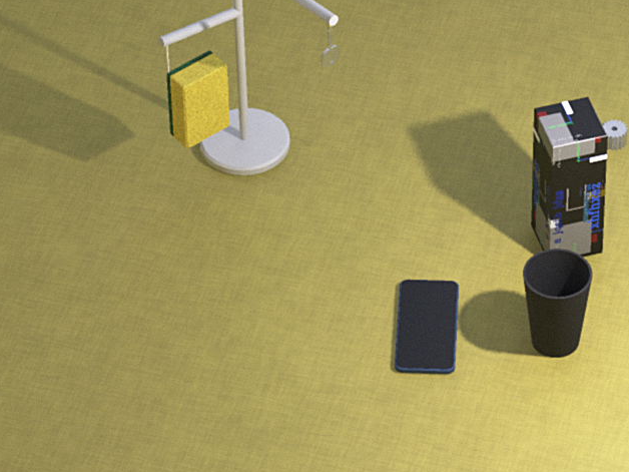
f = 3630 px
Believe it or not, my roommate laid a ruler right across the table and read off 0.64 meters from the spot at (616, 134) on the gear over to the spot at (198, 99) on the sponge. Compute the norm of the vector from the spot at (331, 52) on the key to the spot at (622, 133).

0.55 meters.

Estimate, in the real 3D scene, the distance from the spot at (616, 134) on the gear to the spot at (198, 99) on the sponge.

0.64 meters.

